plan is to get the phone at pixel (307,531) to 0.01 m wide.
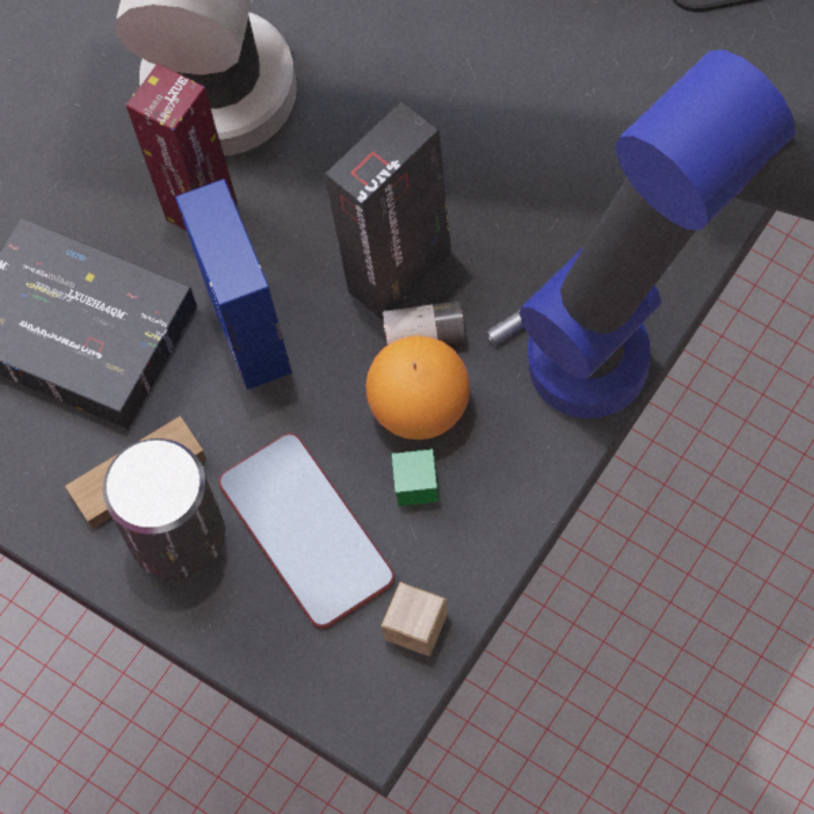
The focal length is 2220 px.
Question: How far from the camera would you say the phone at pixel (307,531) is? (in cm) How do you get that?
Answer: Actual size ~ 7.2 cm
Edges: (266, 557), (345, 503)
Size in pixels = sqrt((345 - 266)**2 + (557 - 503)**2) = 96 px
Distance from the camera = focal length * actual size / size in pixels = 2220 * 7.2 / 96 = 166.5 cm
